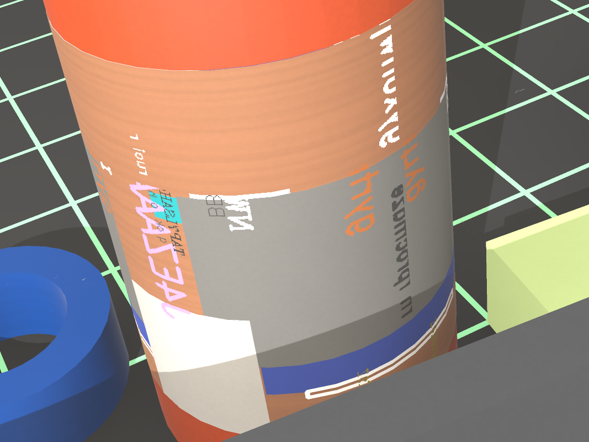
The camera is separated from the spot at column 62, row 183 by 0.3 m.
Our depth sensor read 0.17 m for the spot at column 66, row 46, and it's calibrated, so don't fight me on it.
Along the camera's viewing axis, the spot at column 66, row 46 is 0.17 m out.
